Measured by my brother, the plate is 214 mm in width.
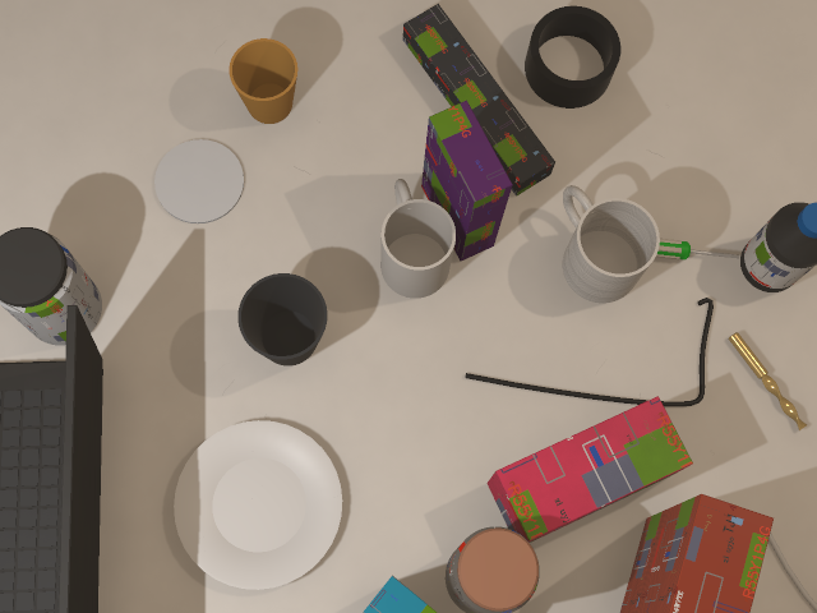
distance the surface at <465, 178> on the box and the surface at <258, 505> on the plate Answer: approximately 502 mm
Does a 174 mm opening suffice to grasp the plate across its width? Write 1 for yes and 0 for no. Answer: 0
